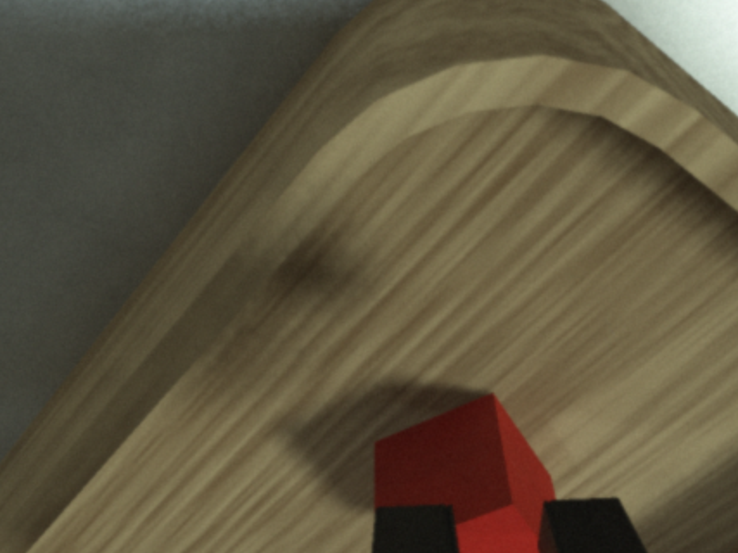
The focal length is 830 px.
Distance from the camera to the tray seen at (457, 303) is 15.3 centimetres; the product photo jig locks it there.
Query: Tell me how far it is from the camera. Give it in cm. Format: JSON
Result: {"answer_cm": 15.3}
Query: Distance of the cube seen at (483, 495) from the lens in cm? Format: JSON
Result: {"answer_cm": 14.8}
